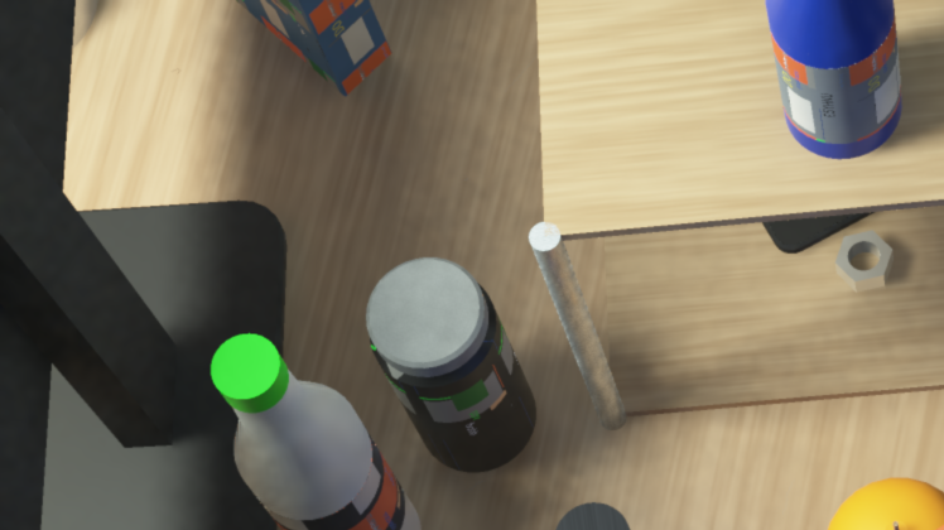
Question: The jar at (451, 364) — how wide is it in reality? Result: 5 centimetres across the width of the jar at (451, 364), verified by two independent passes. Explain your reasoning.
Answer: Physical size ≈ 5.0 cm (as stated)
Answer: 5.0 cm
